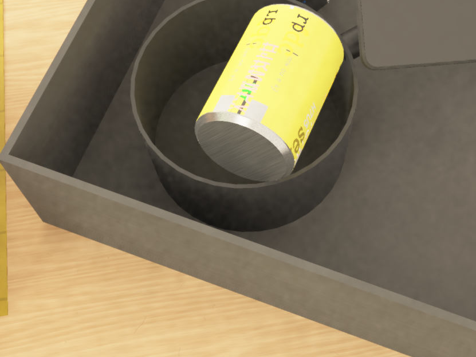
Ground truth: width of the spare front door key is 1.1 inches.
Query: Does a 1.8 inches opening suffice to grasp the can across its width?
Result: Nope.
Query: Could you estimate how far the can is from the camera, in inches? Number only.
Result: 22.1
